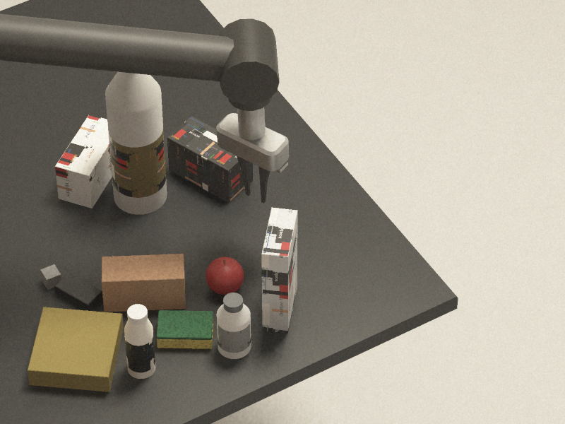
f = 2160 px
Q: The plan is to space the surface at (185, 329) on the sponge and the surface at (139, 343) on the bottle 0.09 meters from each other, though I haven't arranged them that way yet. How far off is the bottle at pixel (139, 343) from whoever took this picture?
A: 3.23 meters.
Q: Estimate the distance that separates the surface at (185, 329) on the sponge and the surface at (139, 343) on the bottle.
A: 0.11 meters.
